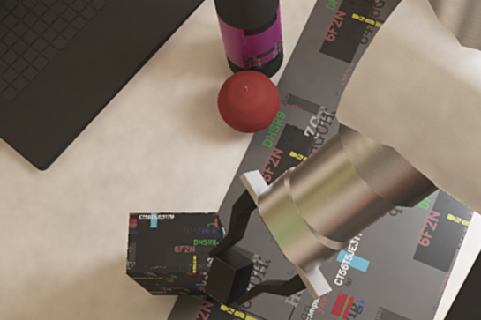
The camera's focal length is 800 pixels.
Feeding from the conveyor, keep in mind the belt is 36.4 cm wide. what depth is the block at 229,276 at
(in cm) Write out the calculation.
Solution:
Actual size ≈ 3.5 cm
Endpoints: (209, 271), (248, 283)
Size in the image = √((248 − 209)² + (283 − 271)²) = 41 px
Depth = focal length × actual size ÷ size in the image = 800 × 3.5 ÷ 41 = 68.3 cm
